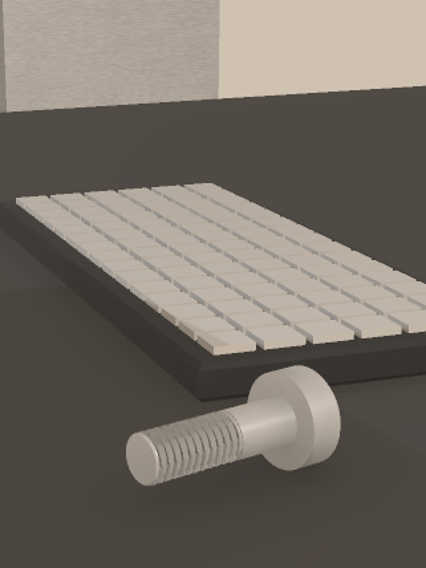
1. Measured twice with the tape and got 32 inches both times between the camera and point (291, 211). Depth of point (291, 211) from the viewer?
32 inches.
